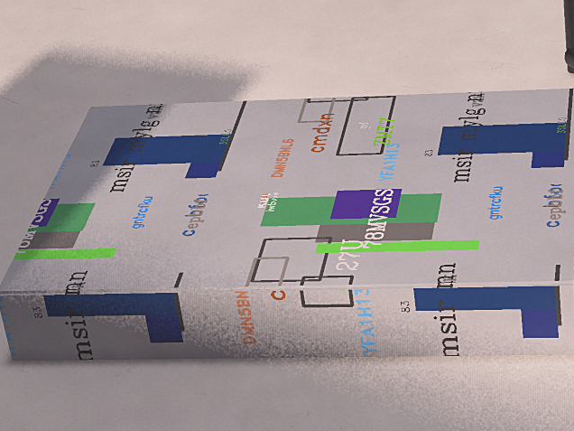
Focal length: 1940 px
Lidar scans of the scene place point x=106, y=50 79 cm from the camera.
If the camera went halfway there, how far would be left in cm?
39.5 cm.
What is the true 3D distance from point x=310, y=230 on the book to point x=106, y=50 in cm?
About 22 cm.
